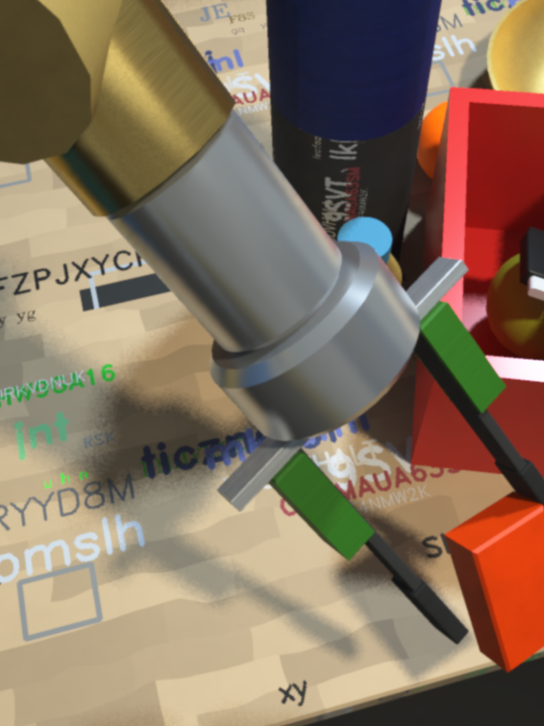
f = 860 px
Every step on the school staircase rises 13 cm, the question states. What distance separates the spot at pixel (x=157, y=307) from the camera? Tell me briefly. The camera is 59.7 cm from the spot at pixel (x=157, y=307).
